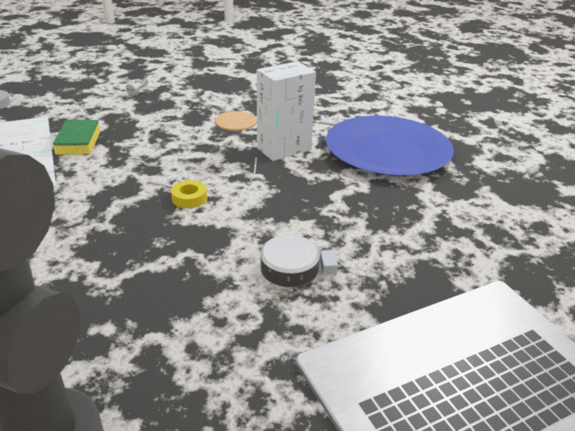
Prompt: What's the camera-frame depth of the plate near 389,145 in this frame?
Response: 113.5 cm

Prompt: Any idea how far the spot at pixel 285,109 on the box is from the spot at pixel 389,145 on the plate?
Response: 24.3 cm

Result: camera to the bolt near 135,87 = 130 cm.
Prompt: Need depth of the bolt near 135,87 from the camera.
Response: 130 cm

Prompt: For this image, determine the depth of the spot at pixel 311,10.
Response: 196.9 cm

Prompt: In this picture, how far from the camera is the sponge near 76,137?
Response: 108.1 cm

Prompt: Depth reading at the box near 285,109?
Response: 103.3 cm

